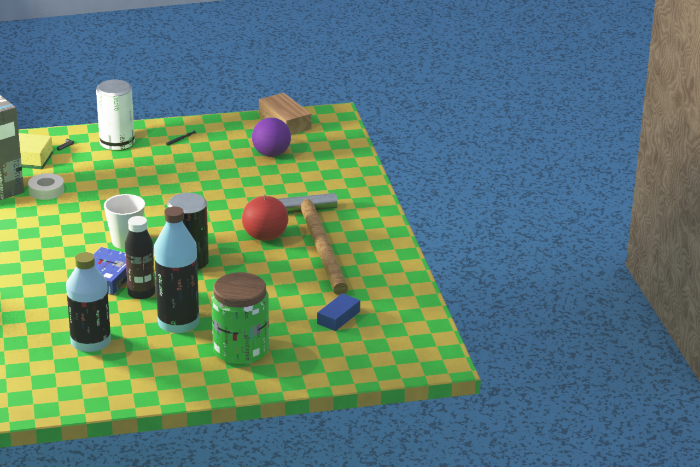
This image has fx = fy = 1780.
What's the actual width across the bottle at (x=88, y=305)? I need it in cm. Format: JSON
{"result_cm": 6}

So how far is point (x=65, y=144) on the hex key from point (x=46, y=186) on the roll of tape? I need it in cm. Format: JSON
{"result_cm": 19}

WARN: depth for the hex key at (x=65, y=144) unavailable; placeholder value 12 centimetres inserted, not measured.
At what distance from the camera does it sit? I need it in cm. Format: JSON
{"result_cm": 338}

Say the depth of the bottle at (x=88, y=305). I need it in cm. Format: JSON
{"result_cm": 276}

